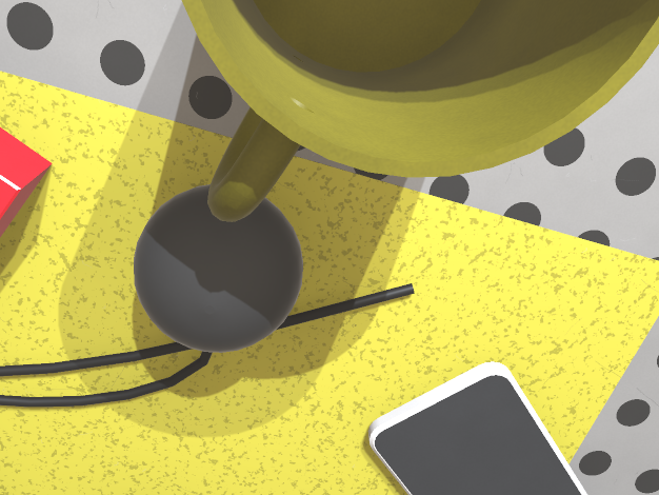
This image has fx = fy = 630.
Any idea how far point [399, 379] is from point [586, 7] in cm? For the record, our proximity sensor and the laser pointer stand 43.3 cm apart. 17.5 cm or so.
